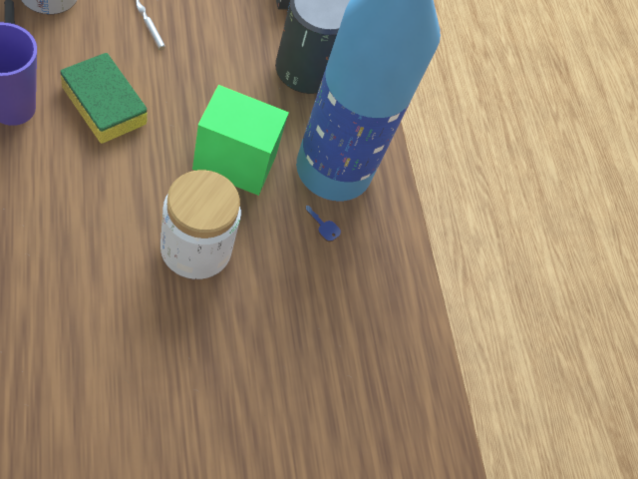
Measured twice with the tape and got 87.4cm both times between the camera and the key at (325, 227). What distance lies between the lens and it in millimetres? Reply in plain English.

874 mm from the camera.

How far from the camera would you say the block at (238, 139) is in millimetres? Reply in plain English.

The depth is 807 mm.

